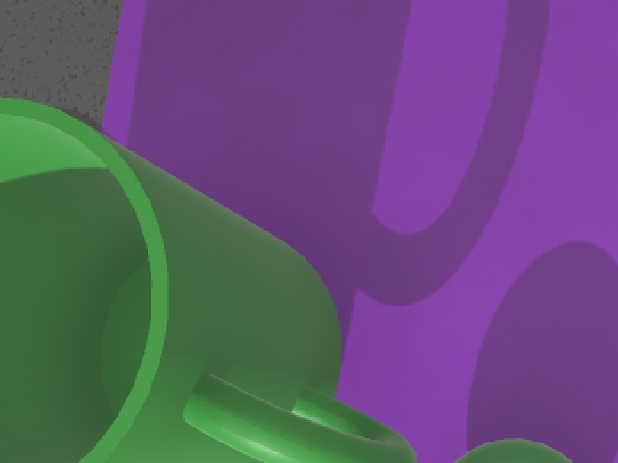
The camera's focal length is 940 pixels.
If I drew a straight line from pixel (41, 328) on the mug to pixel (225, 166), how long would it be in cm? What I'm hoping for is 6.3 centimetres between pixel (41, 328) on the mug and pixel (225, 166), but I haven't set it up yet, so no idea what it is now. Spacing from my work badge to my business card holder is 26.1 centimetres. 7.1
